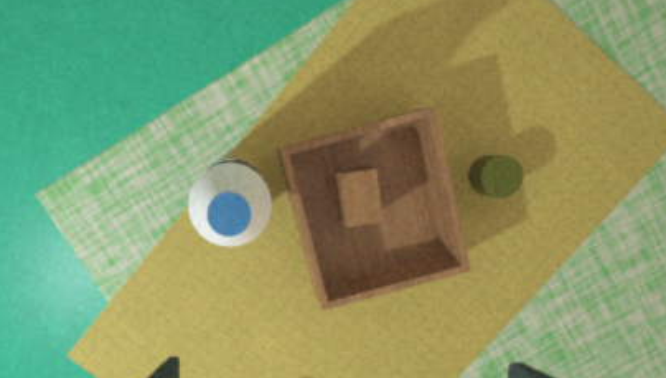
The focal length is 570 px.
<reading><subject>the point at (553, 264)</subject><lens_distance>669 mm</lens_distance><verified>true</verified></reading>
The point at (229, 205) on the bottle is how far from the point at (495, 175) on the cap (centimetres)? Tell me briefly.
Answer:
I get 31.5 centimeters.
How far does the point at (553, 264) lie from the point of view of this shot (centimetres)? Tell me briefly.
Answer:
66.9 centimeters, as you mentioned.
